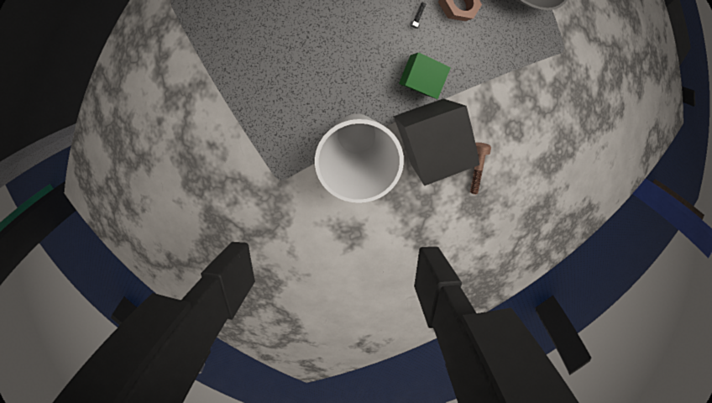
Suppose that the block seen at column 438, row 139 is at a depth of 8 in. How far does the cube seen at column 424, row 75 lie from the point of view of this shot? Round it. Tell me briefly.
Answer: Depth: 8 in.
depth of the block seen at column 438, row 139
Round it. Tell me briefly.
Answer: 8 in.
